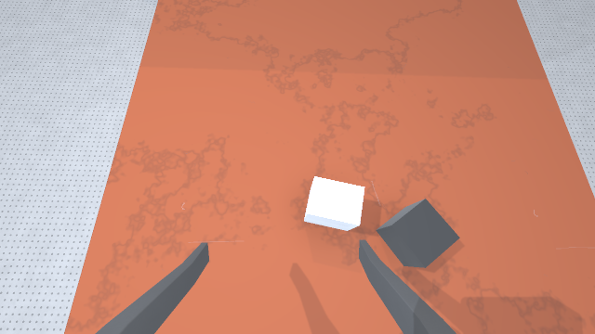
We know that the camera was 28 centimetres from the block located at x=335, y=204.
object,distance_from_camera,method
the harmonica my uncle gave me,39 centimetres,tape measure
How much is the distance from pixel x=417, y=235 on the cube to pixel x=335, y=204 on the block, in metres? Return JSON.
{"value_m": 0.1}

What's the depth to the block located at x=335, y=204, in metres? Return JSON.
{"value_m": 0.28}

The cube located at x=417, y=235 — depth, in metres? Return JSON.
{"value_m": 0.281}

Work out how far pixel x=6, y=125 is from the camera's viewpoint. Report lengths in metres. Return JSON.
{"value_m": 1.3}

